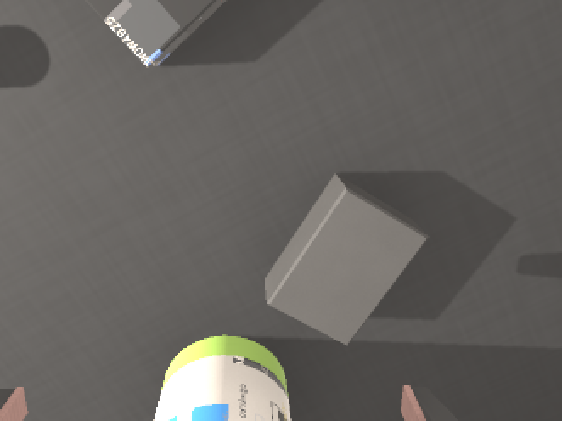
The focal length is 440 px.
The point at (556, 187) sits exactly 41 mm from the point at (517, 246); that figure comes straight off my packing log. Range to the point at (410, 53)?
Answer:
Approx. 232 mm
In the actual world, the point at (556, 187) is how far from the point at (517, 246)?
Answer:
41 mm
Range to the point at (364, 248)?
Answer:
Approx. 234 mm
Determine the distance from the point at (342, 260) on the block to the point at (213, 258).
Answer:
Approx. 77 mm
